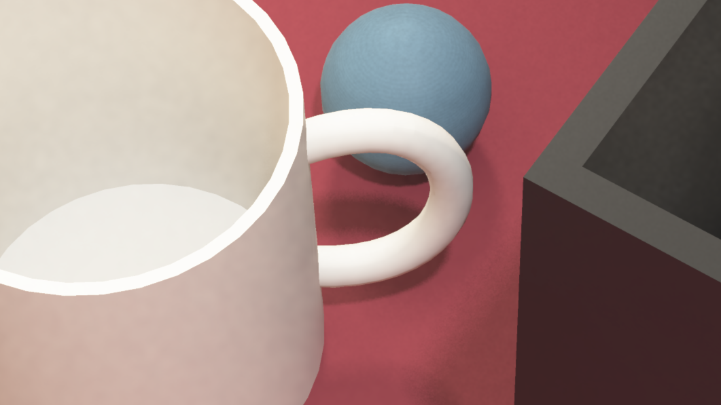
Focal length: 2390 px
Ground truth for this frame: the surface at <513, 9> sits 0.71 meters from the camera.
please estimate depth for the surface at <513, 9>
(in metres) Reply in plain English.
The z-distance from the camera to the surface at <513, 9> is 0.71 meters.
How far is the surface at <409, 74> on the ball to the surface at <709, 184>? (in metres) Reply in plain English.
The straight-line distance between the surface at <409, 74> on the ball and the surface at <709, 184> is 0.12 meters.
